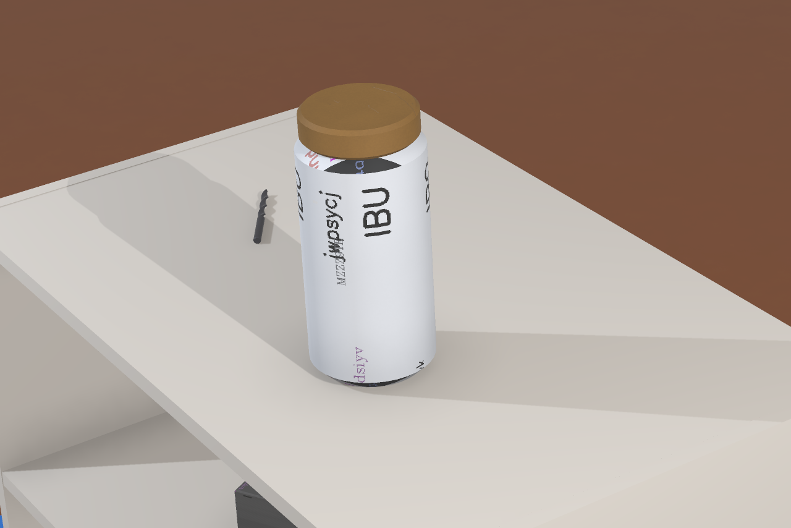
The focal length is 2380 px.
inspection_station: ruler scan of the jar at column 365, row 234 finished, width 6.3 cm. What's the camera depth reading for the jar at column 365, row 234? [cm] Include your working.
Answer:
Physical size: about 6.3 cm (as stated)
Endpoints: (300, 237), (430, 231)
Size in pixels = sqrt((430 - 300)^2 + (237 - 231)^2) = 130 px
Depth = focal length * physical size / size in pixels = 2380 * 6.3 / 130 = 115.3 cm
